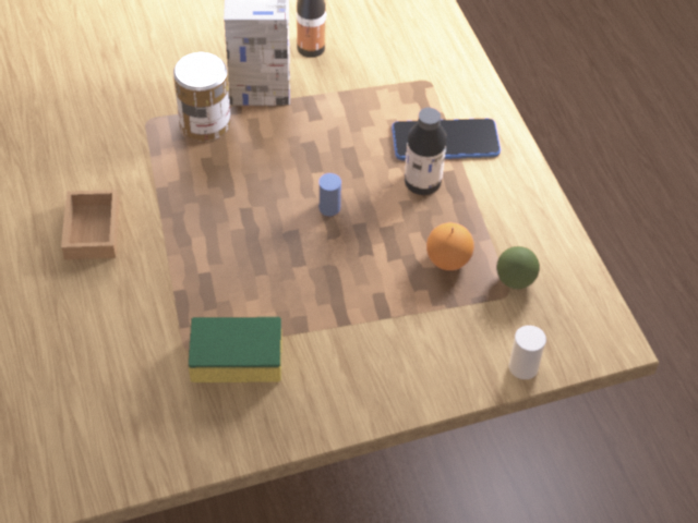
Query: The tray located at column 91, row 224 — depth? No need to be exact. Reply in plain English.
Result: The distance between the lens and the tray located at column 91, row 224 is 1.7 meters.
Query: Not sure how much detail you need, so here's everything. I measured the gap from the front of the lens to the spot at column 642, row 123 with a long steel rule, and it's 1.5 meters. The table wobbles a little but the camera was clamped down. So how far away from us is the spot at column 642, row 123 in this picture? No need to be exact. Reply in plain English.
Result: The camera is separated from the spot at column 642, row 123 by 1.5 meters.
